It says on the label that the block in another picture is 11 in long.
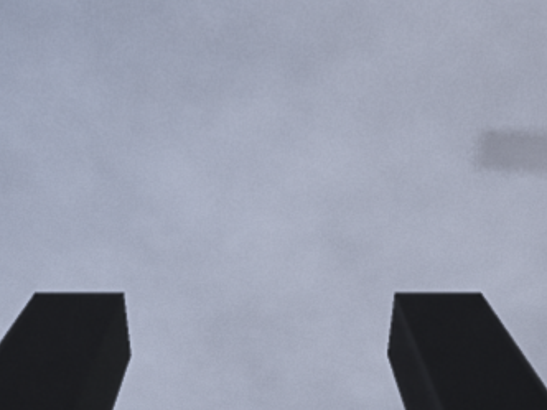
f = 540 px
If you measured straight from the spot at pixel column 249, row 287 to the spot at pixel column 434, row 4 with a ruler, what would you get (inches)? 4.5
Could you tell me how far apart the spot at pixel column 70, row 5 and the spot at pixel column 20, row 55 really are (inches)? 0.9
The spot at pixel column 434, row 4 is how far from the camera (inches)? 6.4
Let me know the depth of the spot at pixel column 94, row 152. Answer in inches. 7.2
